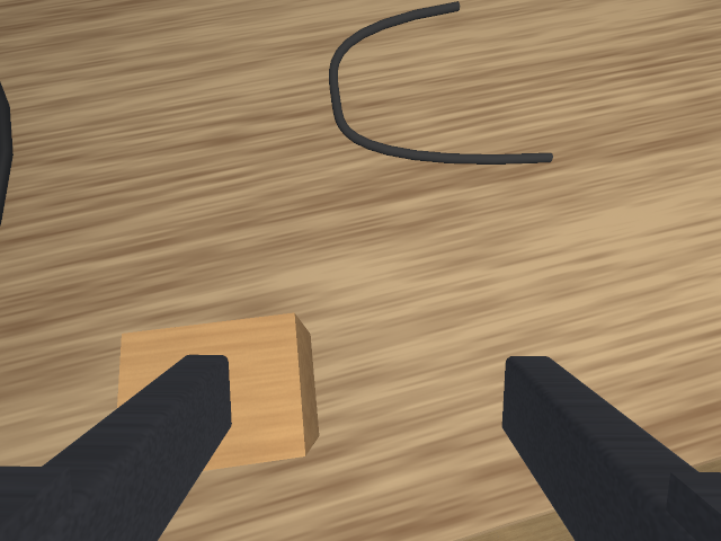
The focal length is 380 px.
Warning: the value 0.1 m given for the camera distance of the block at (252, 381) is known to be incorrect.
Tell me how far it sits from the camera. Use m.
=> 0.14 m
